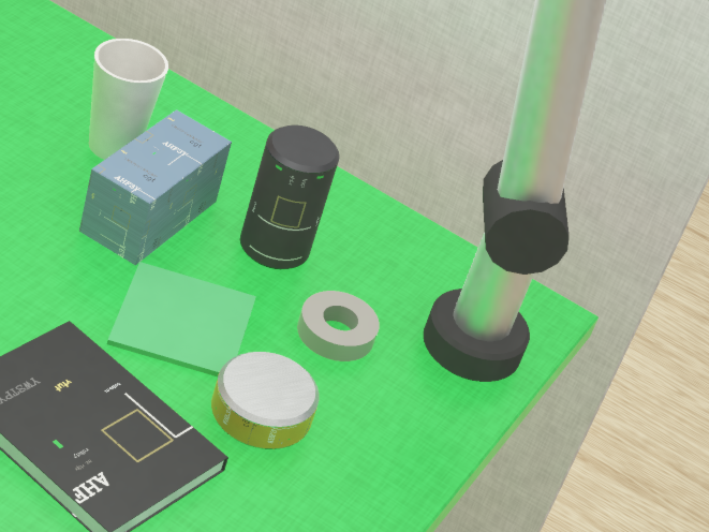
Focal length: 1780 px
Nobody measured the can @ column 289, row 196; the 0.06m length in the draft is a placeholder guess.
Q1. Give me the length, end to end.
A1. 0.13m

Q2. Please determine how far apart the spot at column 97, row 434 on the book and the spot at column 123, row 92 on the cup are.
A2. 0.36m

